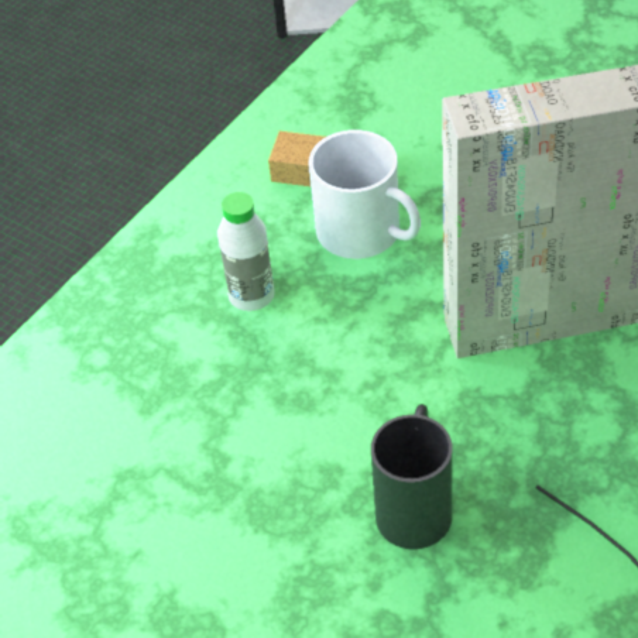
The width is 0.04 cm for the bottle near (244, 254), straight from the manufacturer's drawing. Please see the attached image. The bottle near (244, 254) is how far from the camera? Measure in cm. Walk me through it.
0.04 cm can't be right, so I'll go by the picture.
Actual span ~ 4.3 cm
Opposite edges: (222, 255), (267, 247)
Span in pixels = sqrt((267 - 222)**2 + (255 - 247)**2) = 46 px
Focal length ~ 1520 px
Distance from the camera = focal length * actual span / span in pixels = 1520 * 4.3 / 46 = 142.1 cm
